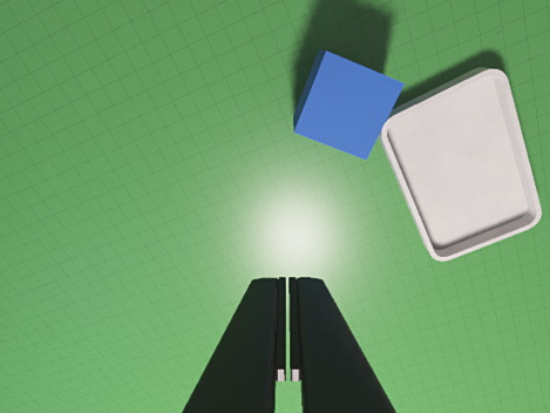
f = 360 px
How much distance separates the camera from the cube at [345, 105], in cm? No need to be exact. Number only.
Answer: 17
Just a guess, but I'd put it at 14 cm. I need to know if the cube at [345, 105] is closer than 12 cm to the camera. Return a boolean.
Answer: False
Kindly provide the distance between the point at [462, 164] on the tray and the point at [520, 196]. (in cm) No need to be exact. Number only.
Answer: 5
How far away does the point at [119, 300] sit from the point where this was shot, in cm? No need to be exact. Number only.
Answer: 28
